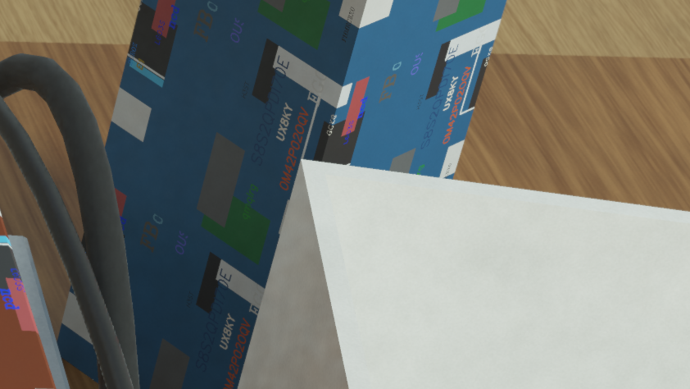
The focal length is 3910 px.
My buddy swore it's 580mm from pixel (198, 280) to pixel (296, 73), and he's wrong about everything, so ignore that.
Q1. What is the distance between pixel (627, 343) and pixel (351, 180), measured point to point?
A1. Straight-line distance, pixel (627, 343) to pixel (351, 180): 99mm.

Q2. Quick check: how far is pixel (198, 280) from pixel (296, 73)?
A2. The vector from pixel (198, 280) to pixel (296, 73) has a length of 79mm.

